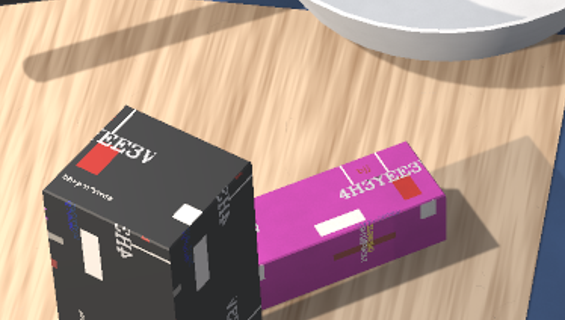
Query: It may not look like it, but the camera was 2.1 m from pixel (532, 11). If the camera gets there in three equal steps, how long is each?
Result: 0.7 m
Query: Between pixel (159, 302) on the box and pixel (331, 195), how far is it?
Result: 0.23 m
